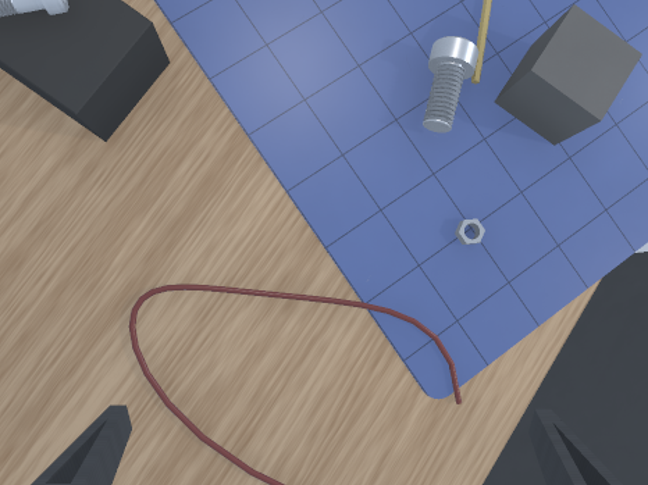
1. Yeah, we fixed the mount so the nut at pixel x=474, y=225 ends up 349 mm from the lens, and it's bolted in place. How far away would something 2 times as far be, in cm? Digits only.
69.8
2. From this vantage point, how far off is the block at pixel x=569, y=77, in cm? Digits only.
31.3
